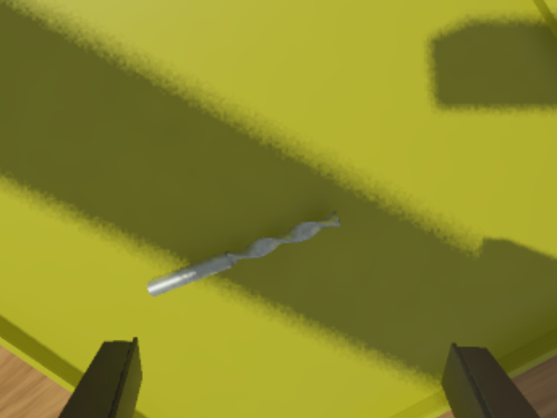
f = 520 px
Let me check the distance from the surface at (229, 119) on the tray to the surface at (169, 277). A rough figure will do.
7 cm.
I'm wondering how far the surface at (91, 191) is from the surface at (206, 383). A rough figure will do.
11 cm.
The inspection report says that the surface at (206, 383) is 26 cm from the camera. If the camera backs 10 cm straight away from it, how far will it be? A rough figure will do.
36 cm.
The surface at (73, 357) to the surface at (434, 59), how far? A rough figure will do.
21 cm.
